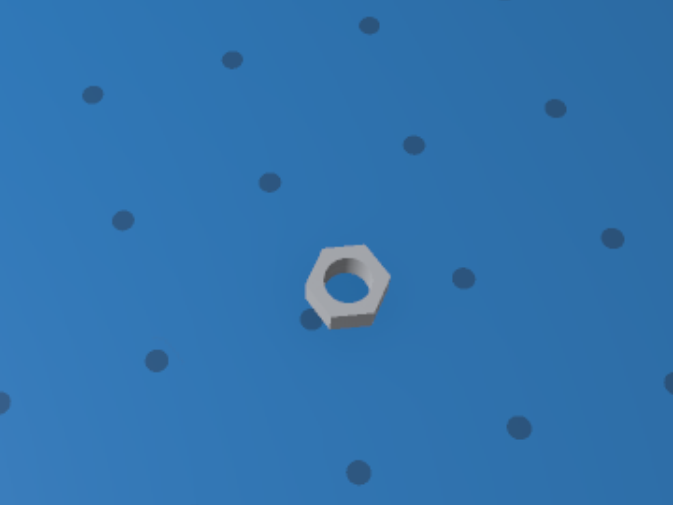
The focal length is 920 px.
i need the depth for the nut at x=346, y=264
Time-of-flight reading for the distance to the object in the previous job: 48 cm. 20.5 cm.
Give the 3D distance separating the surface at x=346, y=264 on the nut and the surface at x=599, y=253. ~5.7 cm
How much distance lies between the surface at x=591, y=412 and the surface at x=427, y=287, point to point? I'd say 4.4 cm.
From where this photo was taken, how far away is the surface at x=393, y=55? The camera is 23.4 cm from the surface at x=393, y=55.
